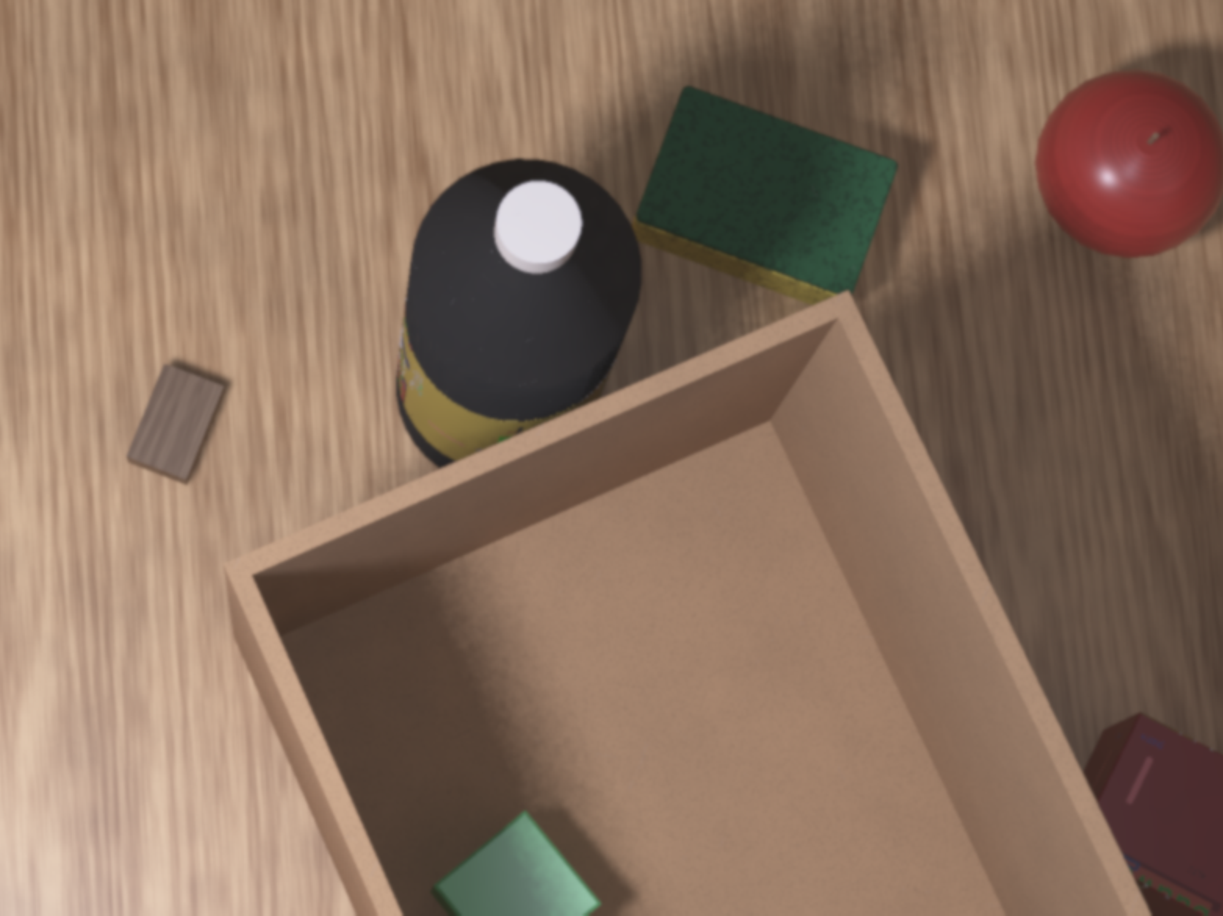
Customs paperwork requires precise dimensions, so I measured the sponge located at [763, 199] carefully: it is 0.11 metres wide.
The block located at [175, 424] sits 1.82 metres from the camera.
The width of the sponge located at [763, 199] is 0.11 metres.
